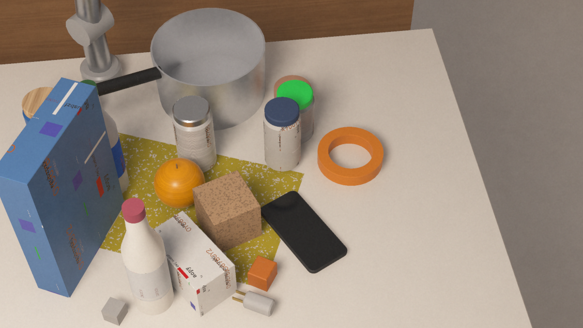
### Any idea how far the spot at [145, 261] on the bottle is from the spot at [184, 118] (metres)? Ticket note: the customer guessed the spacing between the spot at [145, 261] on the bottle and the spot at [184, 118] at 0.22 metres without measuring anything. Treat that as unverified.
Approximately 0.28 metres

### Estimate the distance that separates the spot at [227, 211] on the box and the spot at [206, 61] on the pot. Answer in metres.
Approximately 0.42 metres

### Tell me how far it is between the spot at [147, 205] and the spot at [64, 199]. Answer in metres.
Approximately 0.23 metres

